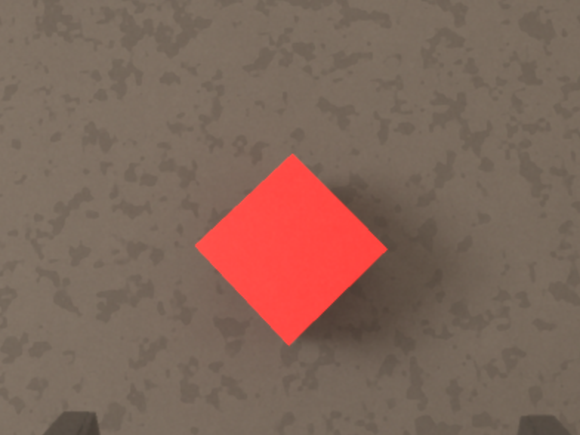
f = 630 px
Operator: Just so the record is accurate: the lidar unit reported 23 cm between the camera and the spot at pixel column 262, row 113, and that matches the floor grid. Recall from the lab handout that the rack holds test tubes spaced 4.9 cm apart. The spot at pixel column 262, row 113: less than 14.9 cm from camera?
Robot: no
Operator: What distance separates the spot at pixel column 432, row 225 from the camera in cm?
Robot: 22.2
